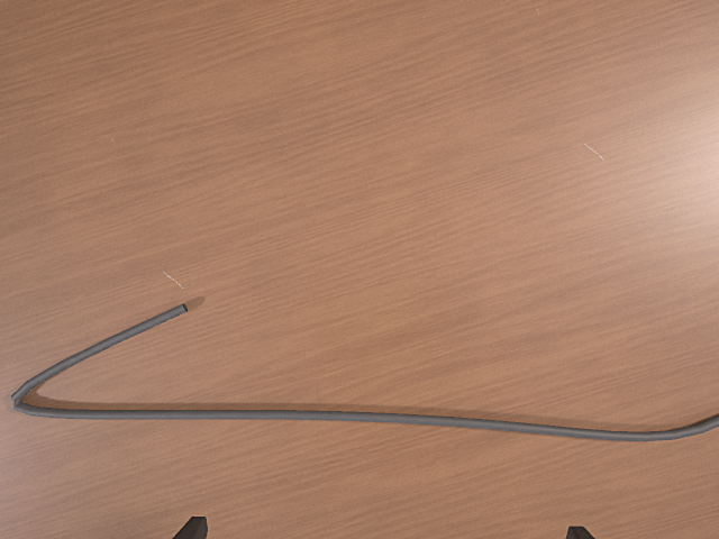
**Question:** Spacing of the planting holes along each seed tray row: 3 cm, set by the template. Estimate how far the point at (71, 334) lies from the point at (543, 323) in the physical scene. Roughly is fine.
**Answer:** They're about 20 cm apart.

